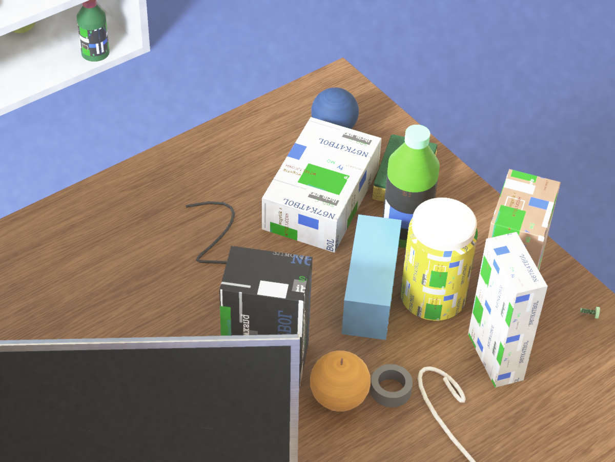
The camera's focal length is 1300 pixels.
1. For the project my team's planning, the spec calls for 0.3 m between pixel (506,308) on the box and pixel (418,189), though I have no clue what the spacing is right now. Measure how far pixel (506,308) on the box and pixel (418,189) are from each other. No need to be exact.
0.2 m
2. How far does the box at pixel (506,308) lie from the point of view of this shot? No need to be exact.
1.5 m
